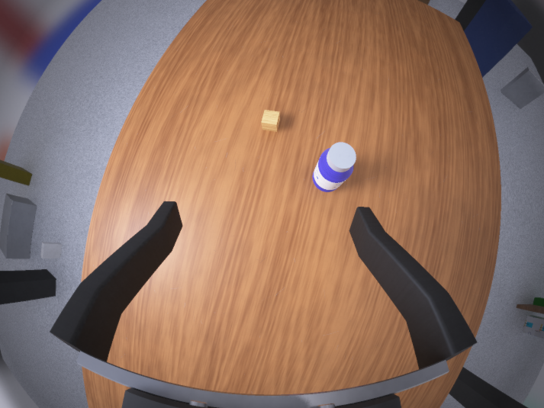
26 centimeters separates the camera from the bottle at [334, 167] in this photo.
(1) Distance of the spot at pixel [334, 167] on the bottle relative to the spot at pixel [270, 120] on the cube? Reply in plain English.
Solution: It comes to 15.4 centimeters.
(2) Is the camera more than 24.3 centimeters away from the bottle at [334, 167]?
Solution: Yep
